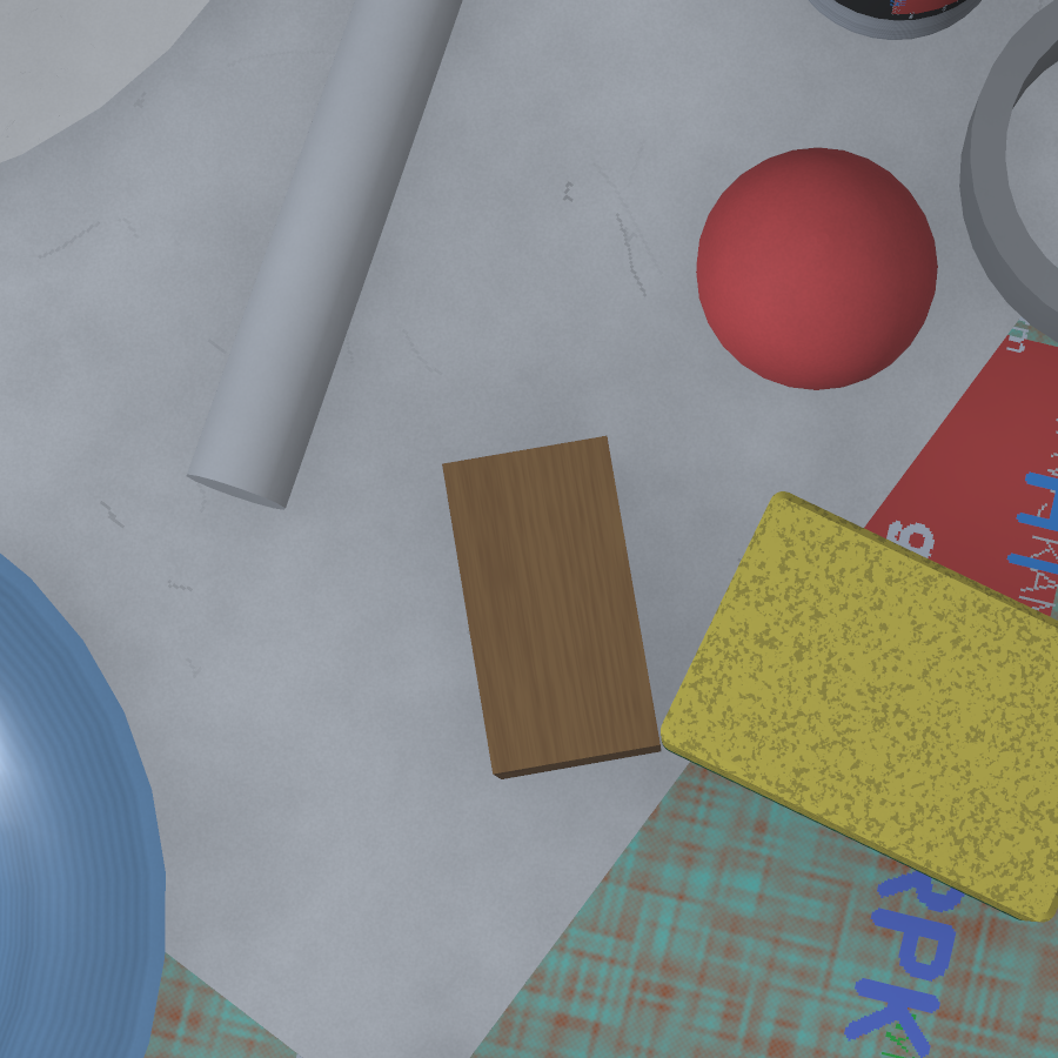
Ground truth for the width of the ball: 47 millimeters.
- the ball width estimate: 47 millimeters
